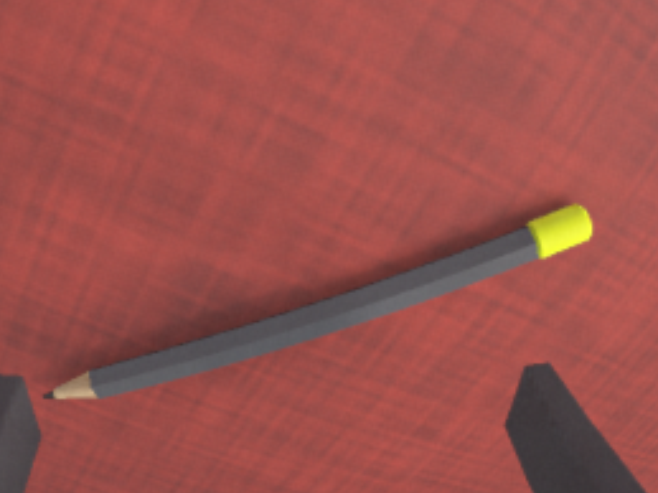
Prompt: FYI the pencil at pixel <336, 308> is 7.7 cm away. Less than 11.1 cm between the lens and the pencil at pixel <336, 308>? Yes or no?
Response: Yes.

